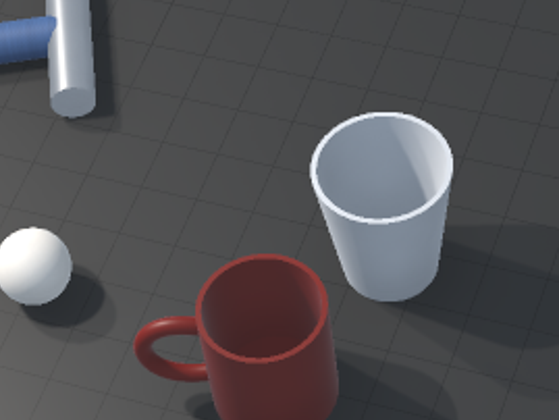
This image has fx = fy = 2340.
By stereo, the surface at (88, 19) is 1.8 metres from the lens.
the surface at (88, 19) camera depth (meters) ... 1.8
